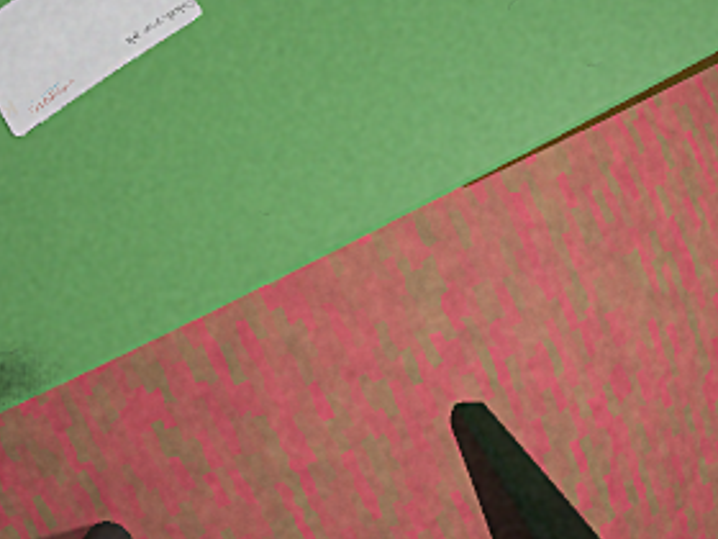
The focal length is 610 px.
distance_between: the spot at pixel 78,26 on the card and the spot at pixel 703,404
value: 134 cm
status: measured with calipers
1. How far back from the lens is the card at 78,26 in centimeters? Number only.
20
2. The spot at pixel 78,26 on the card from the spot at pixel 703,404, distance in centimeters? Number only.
134
